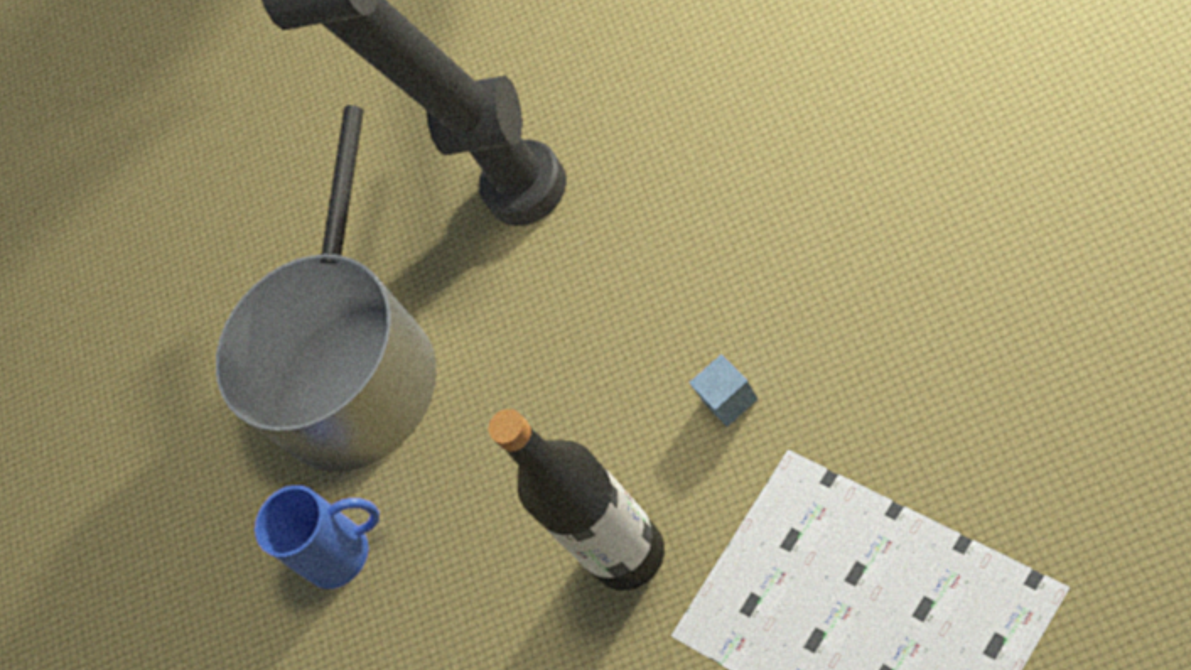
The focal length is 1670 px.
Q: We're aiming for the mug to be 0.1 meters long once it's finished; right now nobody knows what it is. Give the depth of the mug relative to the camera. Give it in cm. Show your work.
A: Real size: about 11.4 cm
Edge pixels: (257, 516), (366, 551)
Apparent size = sqrt((366 - 257)^2 + (551 - 516)^2) = 114 px
Depth = focal length * real size / apparent size = 1670 * 11.4 / 114 = 167.0 cm
